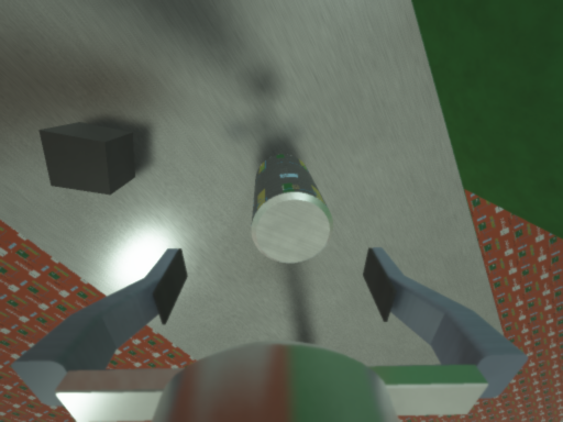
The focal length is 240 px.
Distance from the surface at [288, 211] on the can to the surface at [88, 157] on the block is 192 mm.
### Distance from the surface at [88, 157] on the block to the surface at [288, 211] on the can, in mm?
192

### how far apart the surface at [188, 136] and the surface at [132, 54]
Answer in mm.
86

